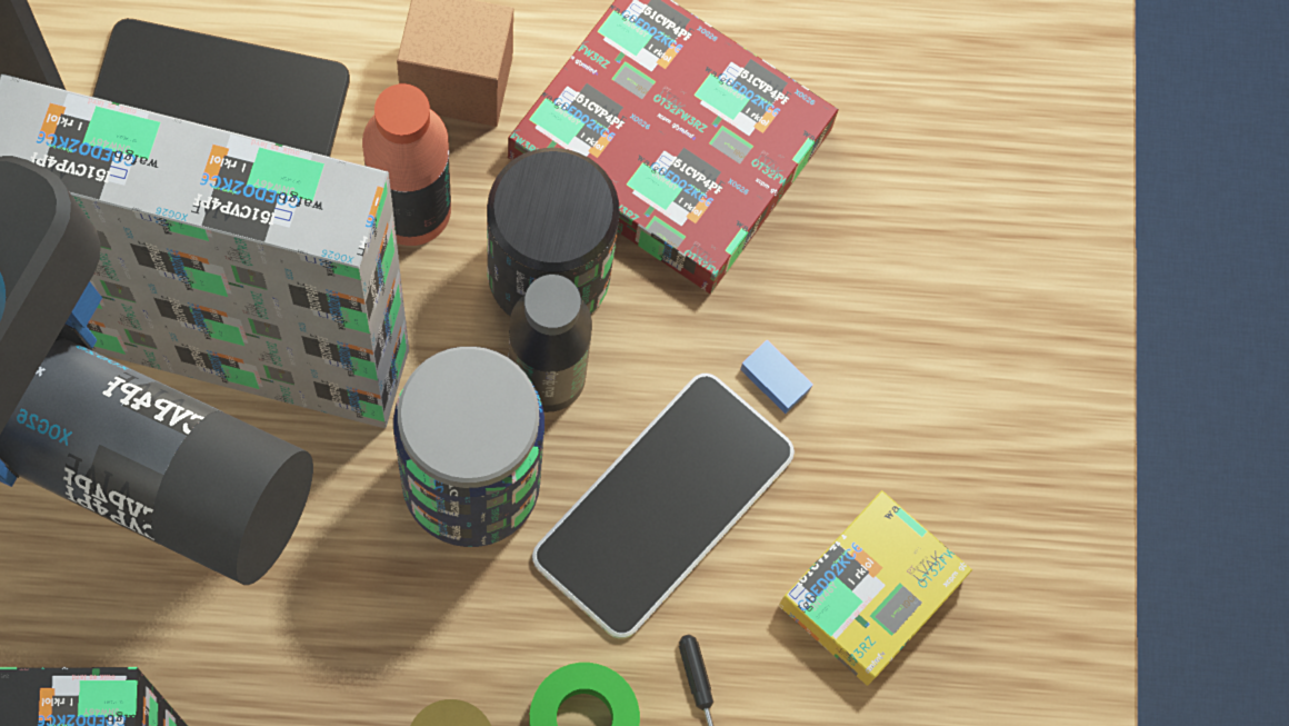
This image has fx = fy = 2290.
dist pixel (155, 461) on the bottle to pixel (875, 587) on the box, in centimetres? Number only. 52.5
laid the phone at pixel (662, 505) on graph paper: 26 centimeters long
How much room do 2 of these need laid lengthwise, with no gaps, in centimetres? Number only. 52
